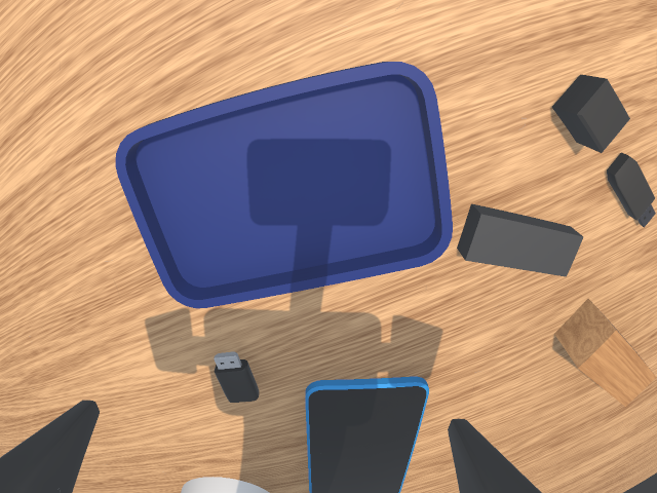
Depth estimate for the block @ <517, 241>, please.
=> 0.178 metres
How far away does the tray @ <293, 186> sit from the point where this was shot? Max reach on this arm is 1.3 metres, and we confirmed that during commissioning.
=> 0.174 metres
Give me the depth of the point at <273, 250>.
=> 0.187 metres
